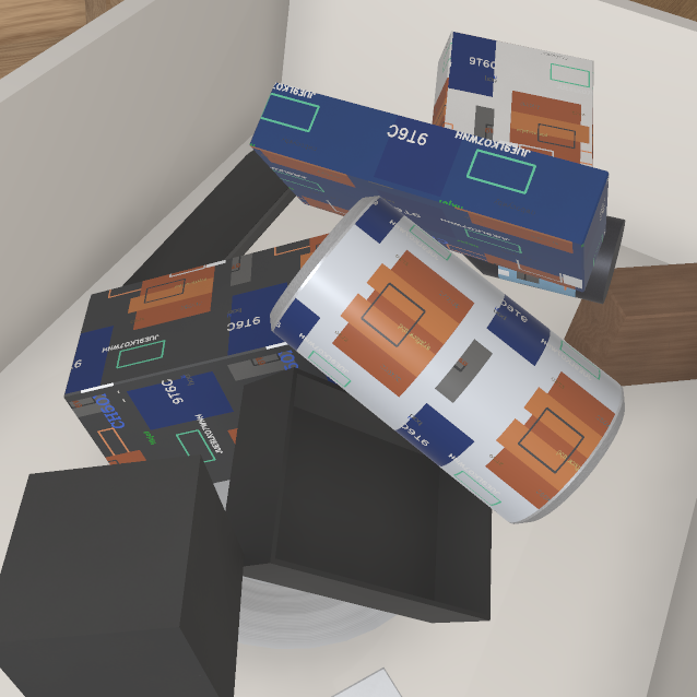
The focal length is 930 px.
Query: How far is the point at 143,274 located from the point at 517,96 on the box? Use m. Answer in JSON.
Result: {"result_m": 0.247}
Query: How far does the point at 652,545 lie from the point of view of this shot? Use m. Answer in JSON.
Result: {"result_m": 0.512}
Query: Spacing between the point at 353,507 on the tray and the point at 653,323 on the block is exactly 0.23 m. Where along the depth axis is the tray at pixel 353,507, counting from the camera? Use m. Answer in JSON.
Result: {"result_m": 0.406}
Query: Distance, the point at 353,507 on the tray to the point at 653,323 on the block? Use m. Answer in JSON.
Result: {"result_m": 0.23}
